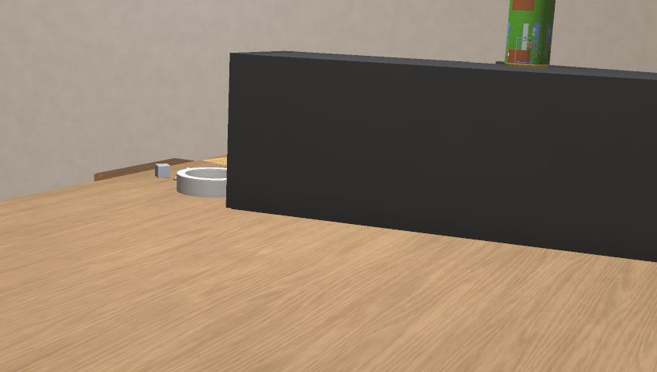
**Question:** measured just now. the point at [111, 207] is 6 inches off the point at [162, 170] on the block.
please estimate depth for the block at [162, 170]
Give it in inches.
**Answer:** ~35.8 inches

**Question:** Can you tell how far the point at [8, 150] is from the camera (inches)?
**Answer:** ~111.7 inches

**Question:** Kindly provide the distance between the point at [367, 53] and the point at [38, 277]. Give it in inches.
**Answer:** ~98.7 inches

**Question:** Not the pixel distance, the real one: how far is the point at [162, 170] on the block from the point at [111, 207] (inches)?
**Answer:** 6 inches

